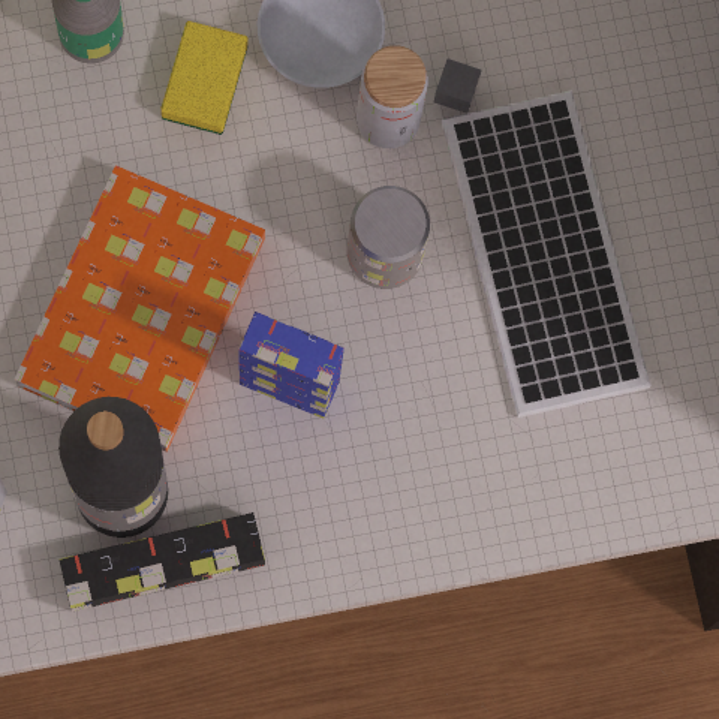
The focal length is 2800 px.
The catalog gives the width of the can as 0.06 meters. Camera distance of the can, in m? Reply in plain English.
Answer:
2.16 meters from the camera.
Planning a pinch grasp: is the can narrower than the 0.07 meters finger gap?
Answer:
Yep
